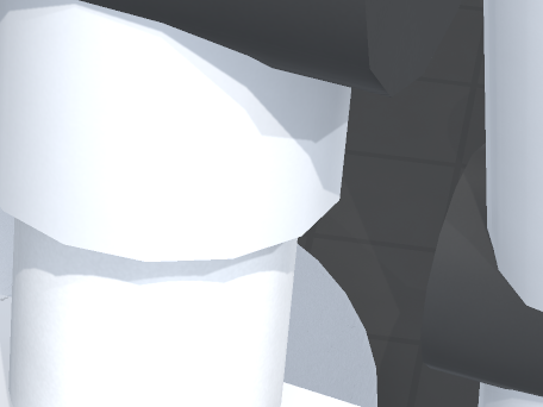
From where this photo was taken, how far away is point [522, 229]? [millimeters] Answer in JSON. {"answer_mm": 879}
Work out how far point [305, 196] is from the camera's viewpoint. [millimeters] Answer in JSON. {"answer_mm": 445}
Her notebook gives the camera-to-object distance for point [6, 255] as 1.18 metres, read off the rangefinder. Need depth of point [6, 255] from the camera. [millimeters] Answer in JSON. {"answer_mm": 1180}
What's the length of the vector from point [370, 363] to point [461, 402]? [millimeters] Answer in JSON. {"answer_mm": 44}
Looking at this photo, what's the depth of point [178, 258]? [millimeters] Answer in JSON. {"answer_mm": 439}
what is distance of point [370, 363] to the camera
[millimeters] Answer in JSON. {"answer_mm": 1116}
